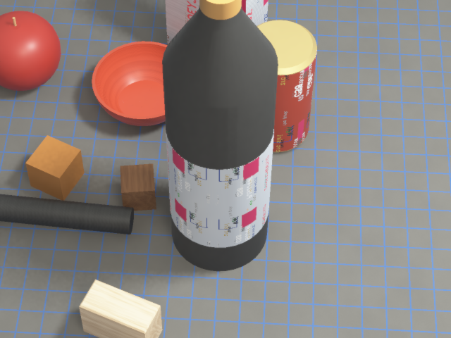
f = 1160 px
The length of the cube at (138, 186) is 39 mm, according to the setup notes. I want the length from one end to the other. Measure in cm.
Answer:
3.9cm
